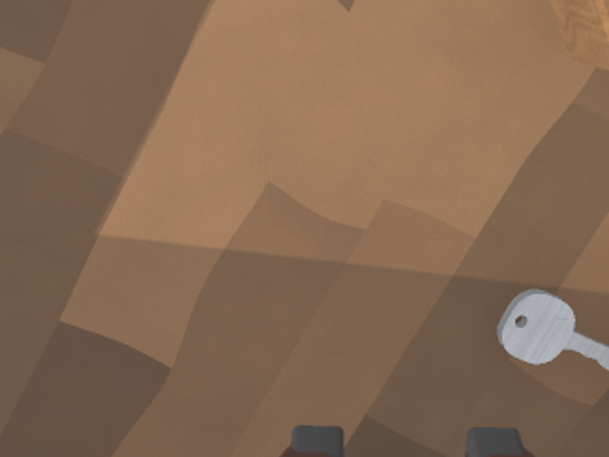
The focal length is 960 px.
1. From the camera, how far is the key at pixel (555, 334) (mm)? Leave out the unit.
291
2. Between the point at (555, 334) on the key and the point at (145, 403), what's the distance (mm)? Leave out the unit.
124
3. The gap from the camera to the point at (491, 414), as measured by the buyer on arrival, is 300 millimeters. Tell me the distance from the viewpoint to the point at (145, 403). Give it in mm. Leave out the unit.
277
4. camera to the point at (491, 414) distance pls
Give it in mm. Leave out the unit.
300
